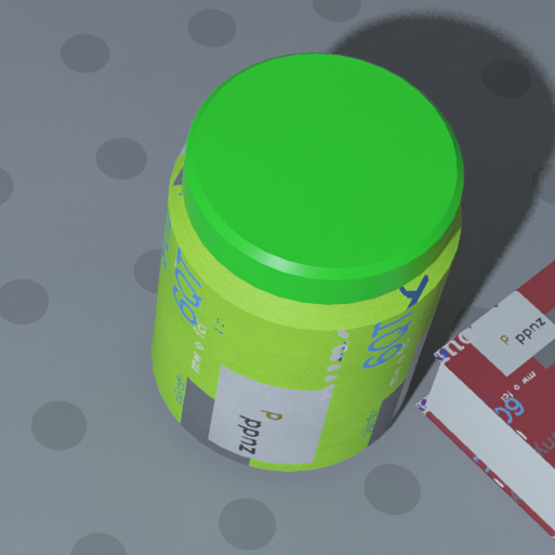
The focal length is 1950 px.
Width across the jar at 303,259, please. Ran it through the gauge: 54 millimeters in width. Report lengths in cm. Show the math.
True size ~ 5.4 cm (given)
Answer: 5.4 cm
